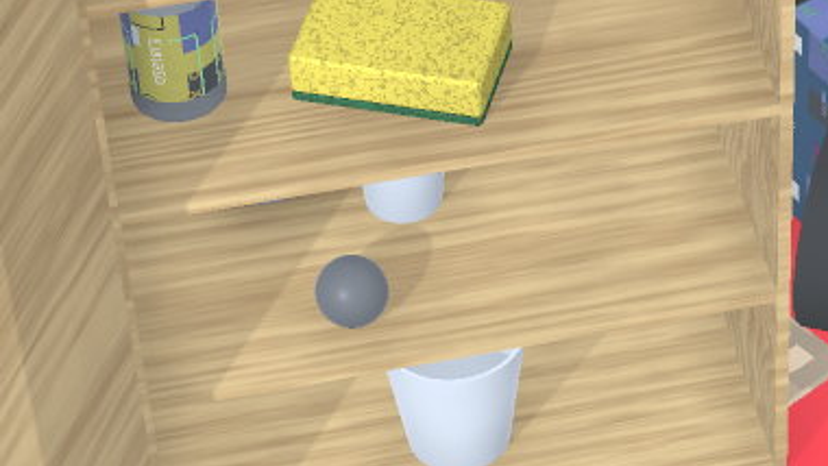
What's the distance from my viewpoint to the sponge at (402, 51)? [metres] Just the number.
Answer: 2.08
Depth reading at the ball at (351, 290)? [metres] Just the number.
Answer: 2.15
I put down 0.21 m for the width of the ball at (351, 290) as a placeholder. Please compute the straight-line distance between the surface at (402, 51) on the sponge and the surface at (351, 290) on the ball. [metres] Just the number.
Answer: 0.15
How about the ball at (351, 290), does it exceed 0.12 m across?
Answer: nope
